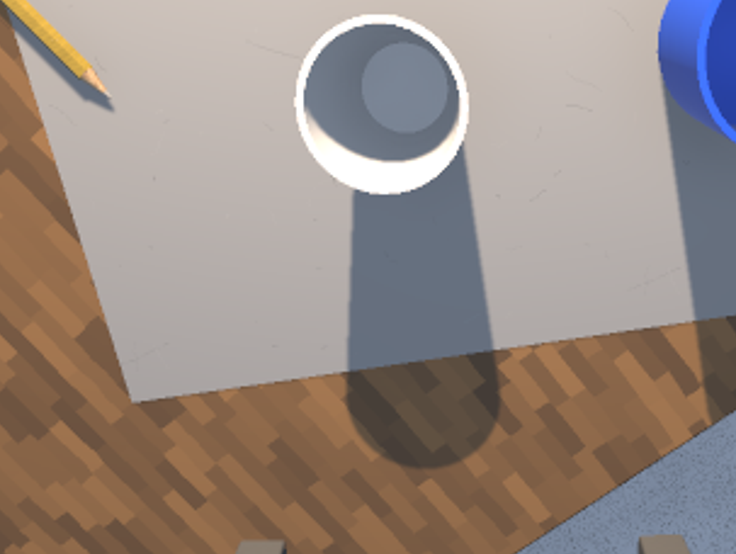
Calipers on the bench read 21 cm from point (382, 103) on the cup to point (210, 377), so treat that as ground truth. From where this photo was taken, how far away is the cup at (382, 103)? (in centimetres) 58 cm
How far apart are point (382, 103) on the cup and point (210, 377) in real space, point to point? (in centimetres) 21 cm
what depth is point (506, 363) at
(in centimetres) 61 cm
